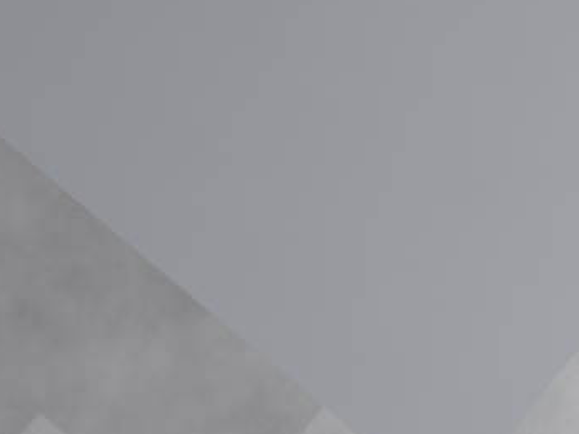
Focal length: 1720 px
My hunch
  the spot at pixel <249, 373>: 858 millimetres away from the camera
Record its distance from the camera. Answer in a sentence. The z-distance from the camera to the spot at pixel <249, 373> is 967 millimetres.
